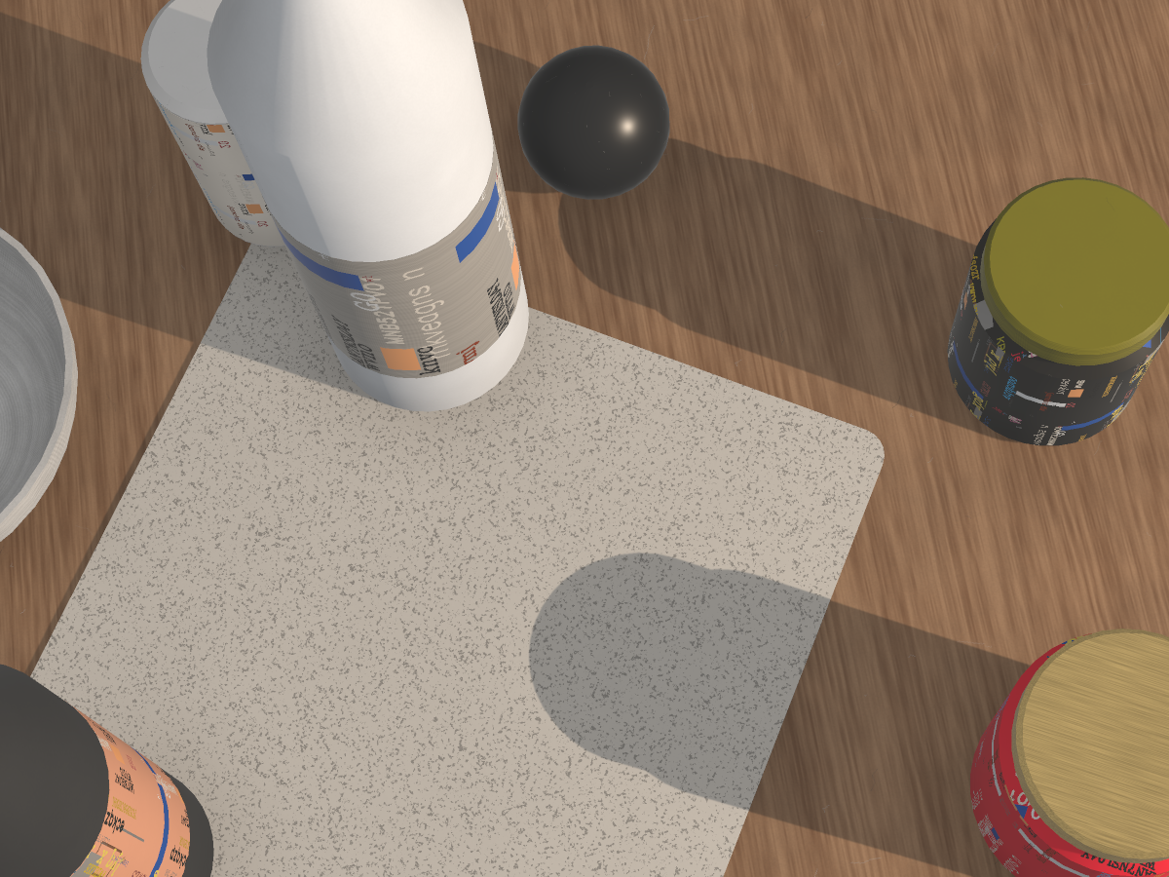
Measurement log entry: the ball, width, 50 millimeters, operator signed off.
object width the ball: 50 millimeters
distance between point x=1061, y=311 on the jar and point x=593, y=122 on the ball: 165 millimeters
